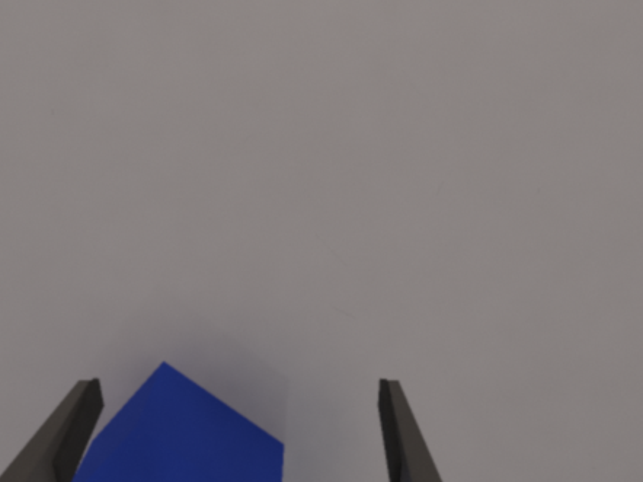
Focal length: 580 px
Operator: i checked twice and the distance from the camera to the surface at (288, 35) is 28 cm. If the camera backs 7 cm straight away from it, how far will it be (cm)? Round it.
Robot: 35
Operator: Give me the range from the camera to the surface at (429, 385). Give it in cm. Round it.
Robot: 36
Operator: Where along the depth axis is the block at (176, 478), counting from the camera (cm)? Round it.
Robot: 30
